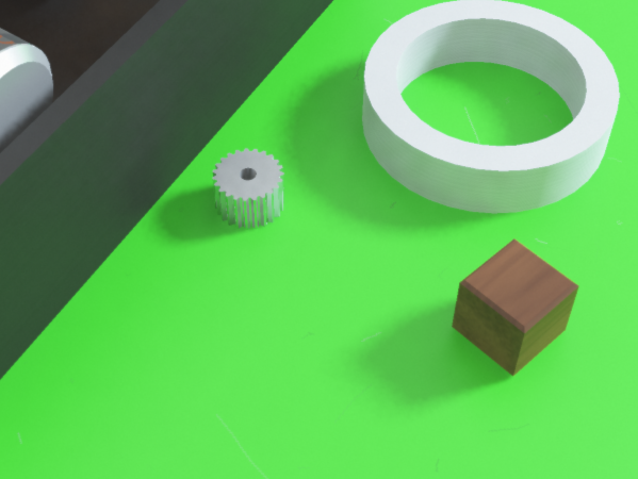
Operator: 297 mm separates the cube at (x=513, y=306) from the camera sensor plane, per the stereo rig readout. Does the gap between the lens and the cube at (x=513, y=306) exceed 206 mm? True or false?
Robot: true
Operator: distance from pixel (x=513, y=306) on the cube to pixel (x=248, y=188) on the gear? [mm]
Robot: 92
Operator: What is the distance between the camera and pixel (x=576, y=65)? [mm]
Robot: 368
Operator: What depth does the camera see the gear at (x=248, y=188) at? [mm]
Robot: 337
